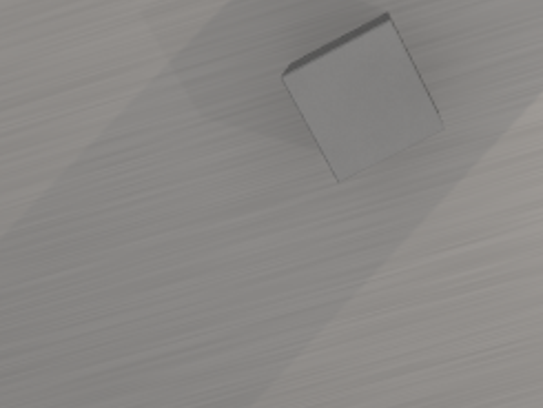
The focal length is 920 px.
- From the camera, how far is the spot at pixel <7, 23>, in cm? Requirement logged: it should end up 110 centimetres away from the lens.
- 26.5 centimetres
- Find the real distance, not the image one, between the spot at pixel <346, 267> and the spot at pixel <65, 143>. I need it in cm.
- 8.8 centimetres
